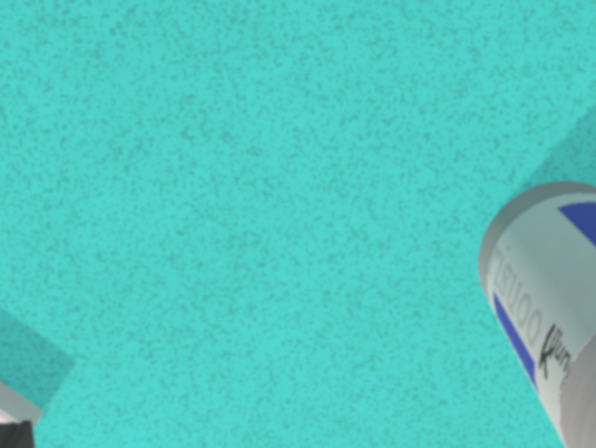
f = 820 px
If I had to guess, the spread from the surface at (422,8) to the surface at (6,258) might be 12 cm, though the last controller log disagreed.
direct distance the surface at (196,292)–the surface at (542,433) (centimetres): 13.6
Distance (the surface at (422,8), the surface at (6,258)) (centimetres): 15.9
